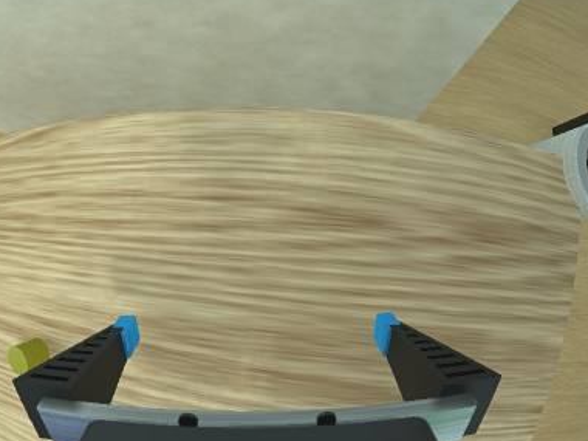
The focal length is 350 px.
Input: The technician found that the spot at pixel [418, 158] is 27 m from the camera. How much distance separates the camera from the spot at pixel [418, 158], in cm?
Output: Roughly 27.1 centimetres. The 27 m figure must have the wrong number or unit.
